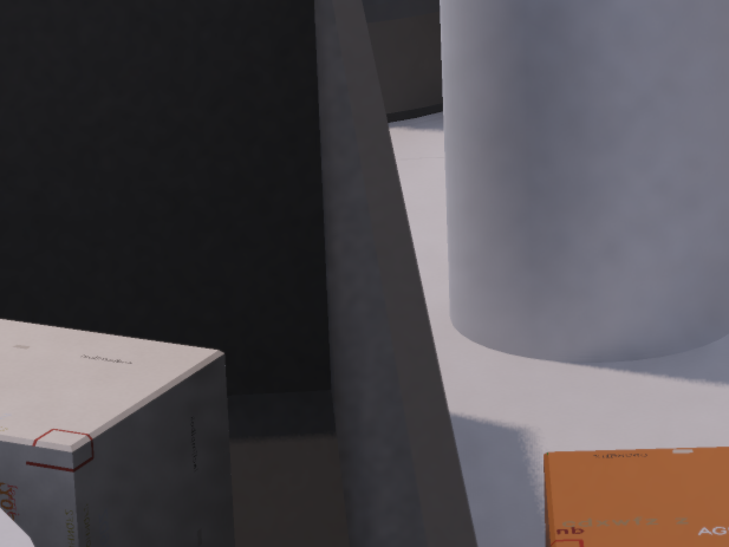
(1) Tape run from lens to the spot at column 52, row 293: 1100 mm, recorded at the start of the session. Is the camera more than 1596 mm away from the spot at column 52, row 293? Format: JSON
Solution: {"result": false}
